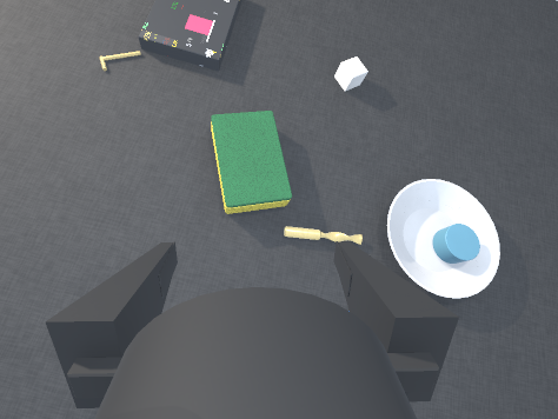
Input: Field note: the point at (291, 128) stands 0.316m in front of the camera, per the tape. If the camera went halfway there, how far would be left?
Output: 0.158m
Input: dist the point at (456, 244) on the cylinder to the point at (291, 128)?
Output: 0.182m
